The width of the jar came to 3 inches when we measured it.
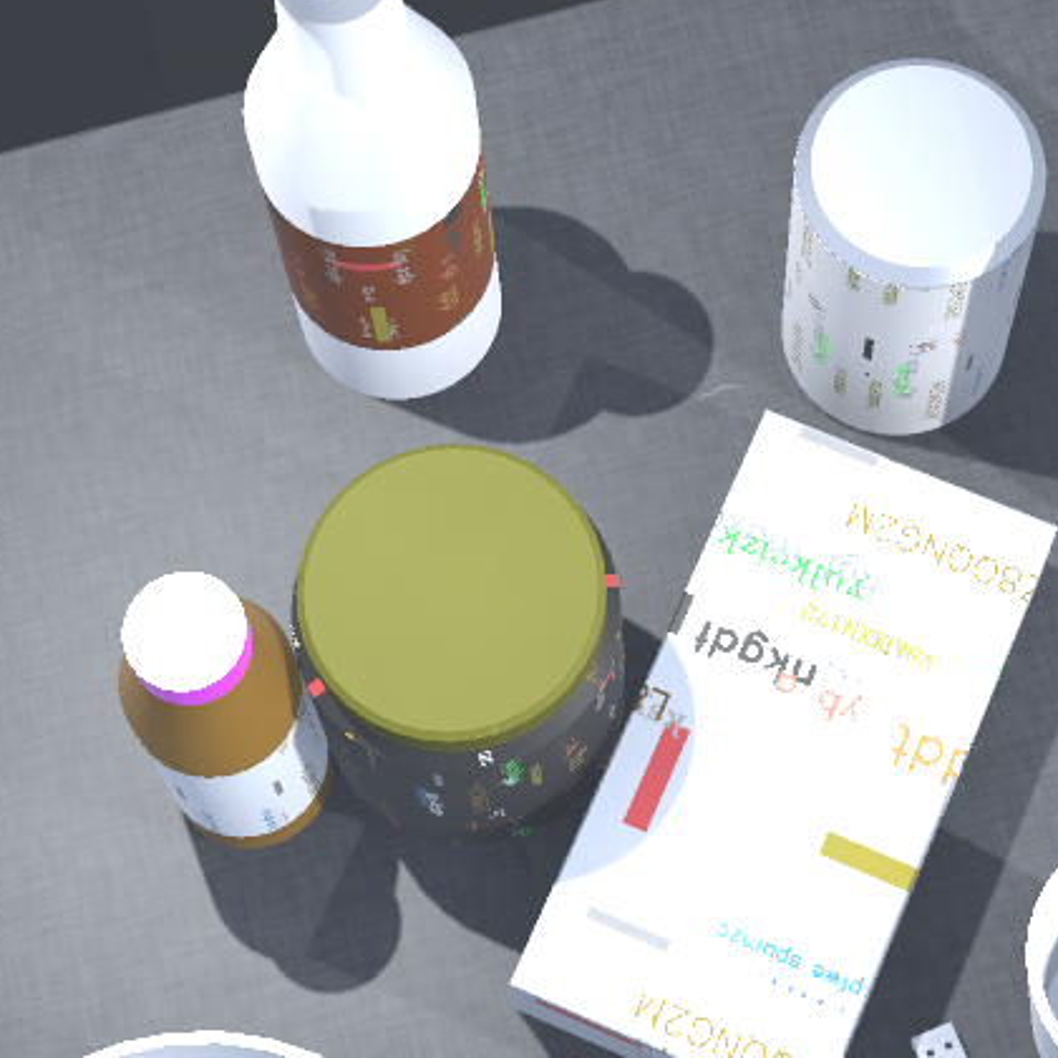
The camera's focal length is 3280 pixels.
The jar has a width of 3 inches.
